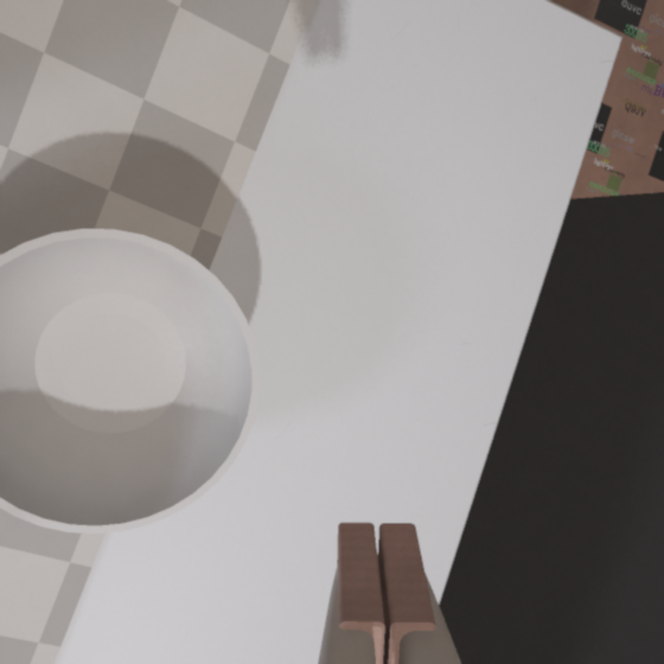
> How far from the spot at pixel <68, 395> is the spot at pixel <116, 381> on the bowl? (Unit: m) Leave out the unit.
0.02
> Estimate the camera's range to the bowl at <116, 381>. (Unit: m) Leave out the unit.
0.26
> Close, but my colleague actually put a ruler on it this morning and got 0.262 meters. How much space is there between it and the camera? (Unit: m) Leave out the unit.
0.262
